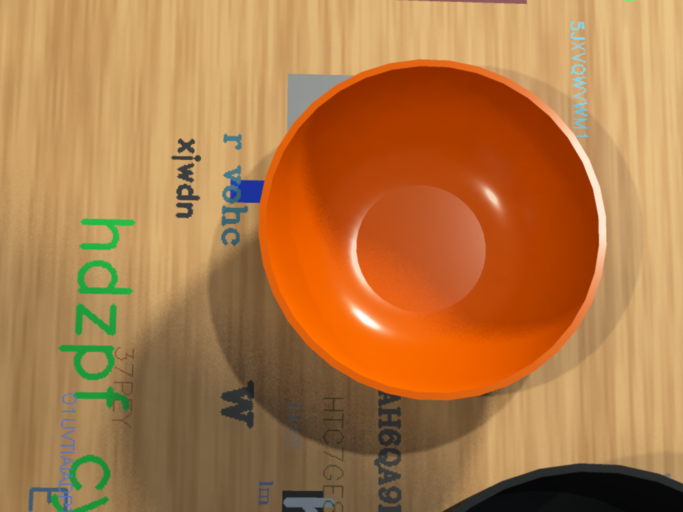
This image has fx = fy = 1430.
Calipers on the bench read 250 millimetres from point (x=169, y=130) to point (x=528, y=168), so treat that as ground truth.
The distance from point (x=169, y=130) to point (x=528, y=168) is 250 millimetres.
